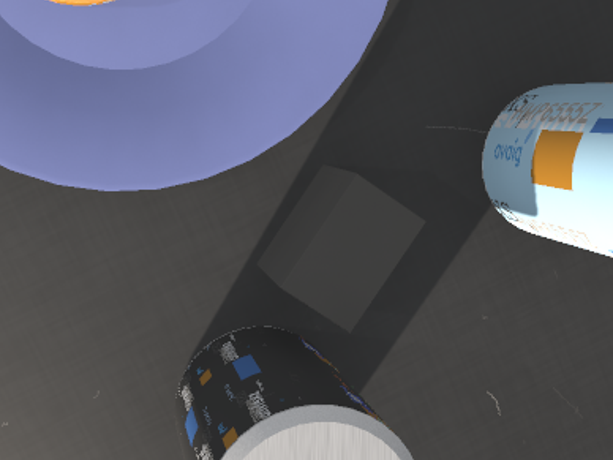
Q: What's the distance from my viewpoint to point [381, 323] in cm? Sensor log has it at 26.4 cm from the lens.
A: 26.4 centimeters
